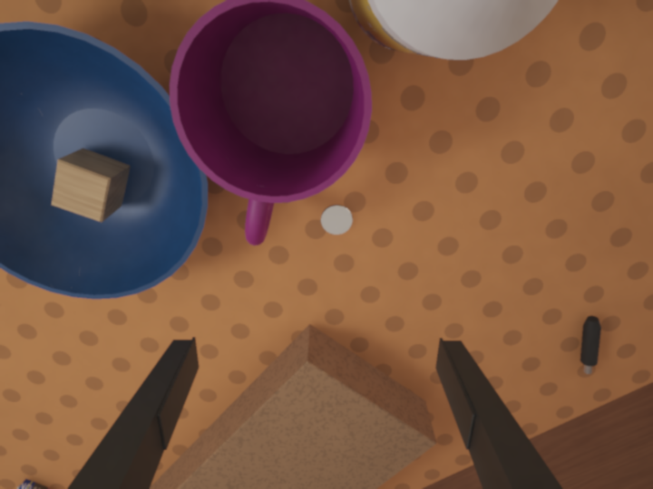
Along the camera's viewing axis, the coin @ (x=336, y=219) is 280 mm out.
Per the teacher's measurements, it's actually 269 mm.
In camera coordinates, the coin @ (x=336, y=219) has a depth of 269 mm.
